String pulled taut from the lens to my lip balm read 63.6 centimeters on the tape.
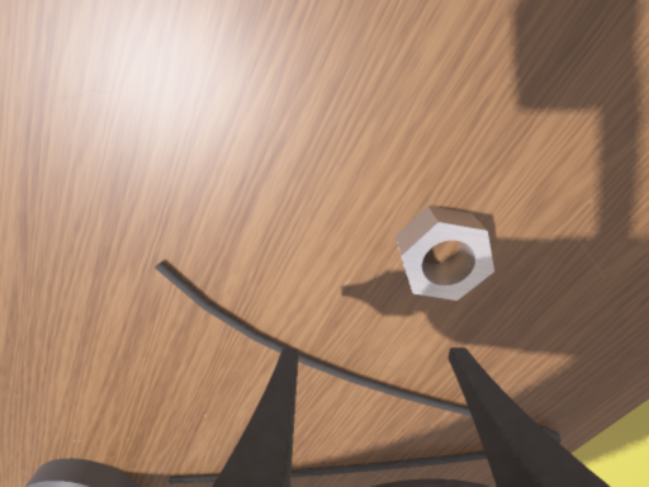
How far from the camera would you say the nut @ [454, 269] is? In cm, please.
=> 17.3 centimeters.
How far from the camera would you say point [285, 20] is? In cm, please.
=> 13.5 centimeters.
